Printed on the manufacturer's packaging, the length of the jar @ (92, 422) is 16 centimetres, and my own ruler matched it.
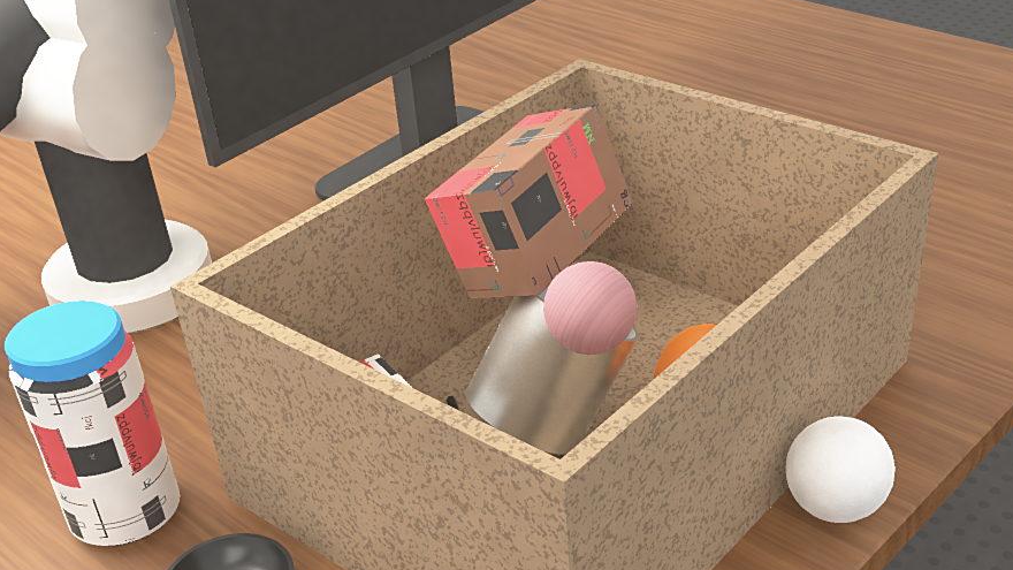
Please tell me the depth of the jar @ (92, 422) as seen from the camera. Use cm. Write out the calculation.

True size = 16.0 cm, as given
Endpoints: (51, 306), (139, 539)
Size in pixels = sqrt((139 - 51)**2 + (539 - 306)**2) = 249 px
Focal length ~ 1240 px
Depth = focal length * true size / size in pixels = 1240 * 16.0 / 249 = 79.7 cm
